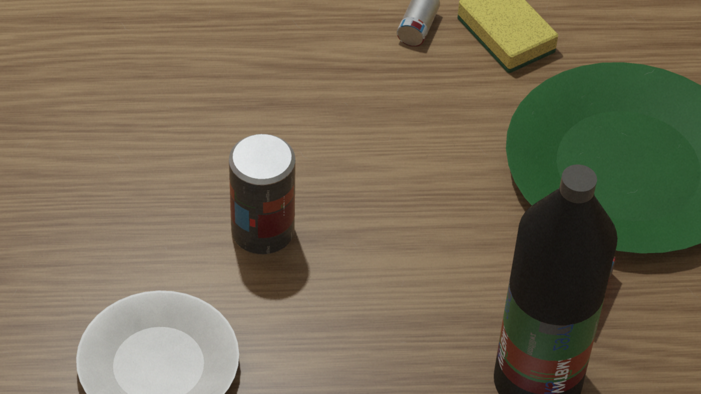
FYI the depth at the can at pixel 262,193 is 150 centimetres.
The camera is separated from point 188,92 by 169 centimetres.
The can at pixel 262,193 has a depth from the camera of 150 centimetres.
